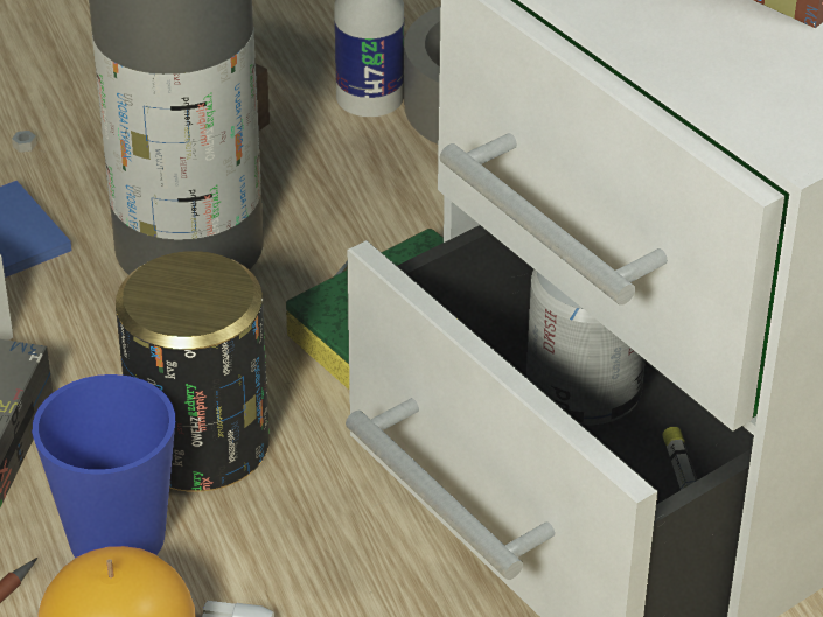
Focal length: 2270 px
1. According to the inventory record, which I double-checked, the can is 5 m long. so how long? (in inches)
About 5 inches, going by the photo. Is 5 m a typo?
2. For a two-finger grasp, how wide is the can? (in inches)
2.8 inches
